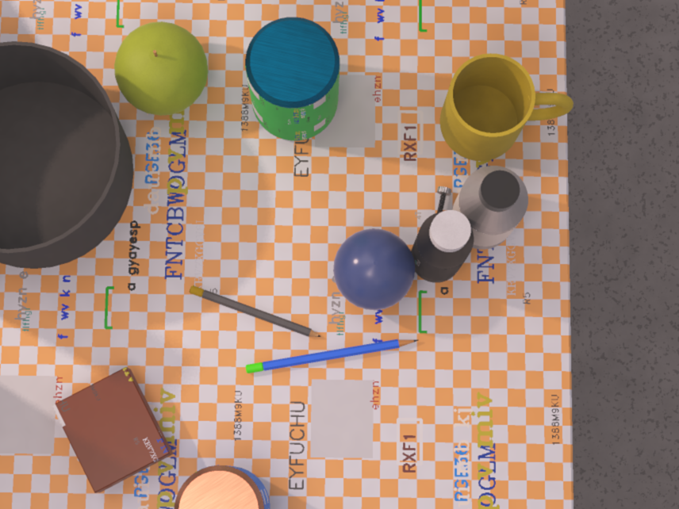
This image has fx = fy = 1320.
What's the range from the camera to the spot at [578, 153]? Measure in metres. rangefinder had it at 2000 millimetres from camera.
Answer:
2
